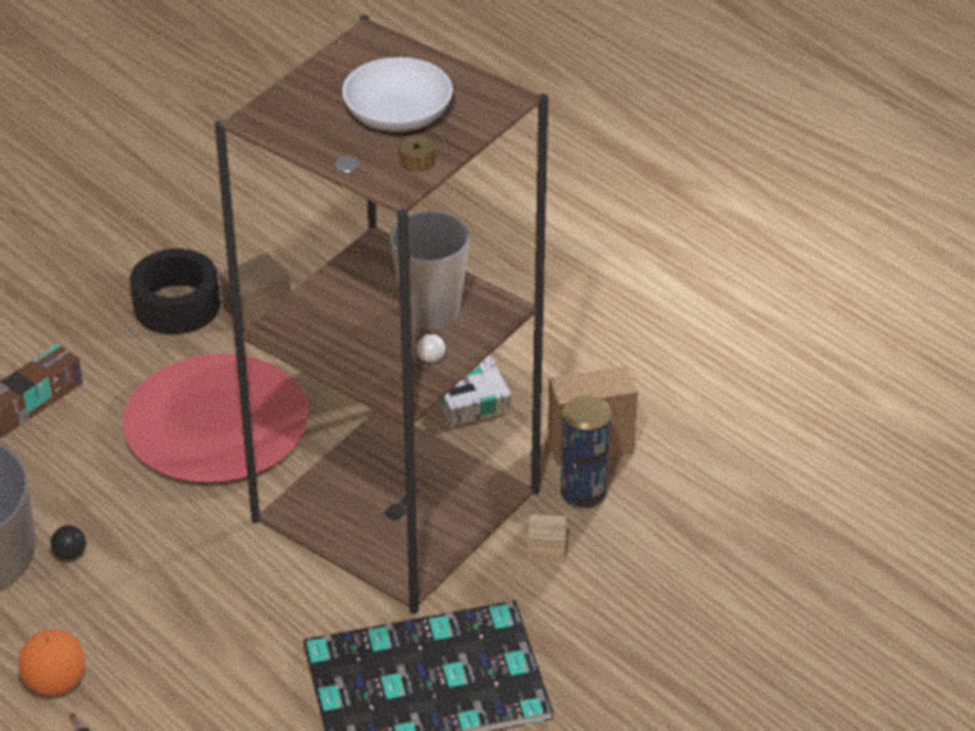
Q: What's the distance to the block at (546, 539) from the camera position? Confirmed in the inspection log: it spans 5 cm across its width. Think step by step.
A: True span ≈ 5.0 cm, as given
Endpoints: (527, 538), (564, 540)
Apparent span = sqrt((564 - 527)^2 + (540 - 538)^2) = 37 px
Focal length ≈ 2440 px
Depth = focal length * true span / apparent span = 2440 * 5.0 / 37 = 329.7 cm
